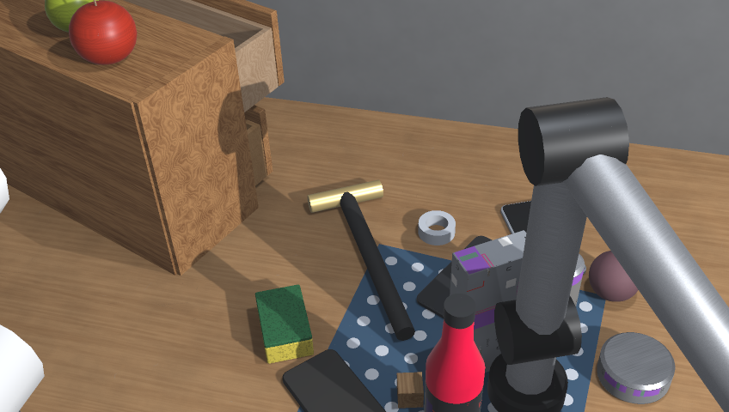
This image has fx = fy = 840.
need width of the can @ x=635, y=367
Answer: 8.3 centimeters
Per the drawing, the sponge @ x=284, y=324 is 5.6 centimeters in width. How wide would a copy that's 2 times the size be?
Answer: 11.2 centimeters
